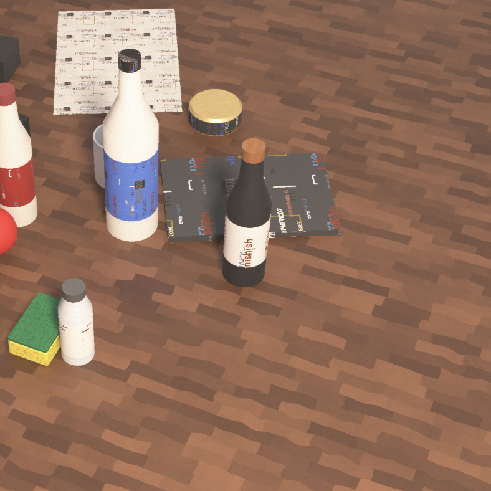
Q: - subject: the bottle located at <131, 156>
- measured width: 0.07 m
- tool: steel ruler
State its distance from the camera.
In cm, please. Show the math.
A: Real size = 7.0 cm (your figure)
Edges: (103, 144), (157, 144)
Size in pixels = 157 - 103 = 54 px
Focal length ≈ 1170 px
Depth = focal length · real size / size in pixels = 1170 · 7.0 / 54 = 151.7 cm
